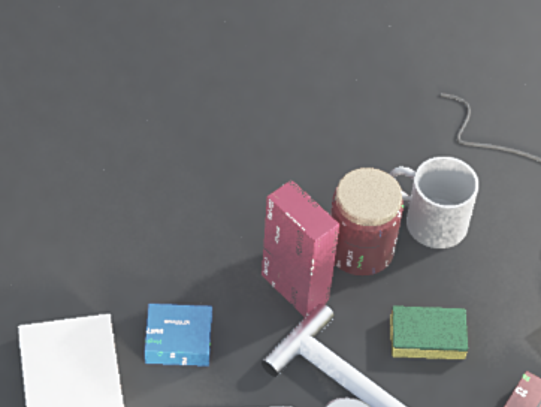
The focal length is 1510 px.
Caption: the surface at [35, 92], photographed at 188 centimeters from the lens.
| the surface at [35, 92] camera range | 188 centimeters |
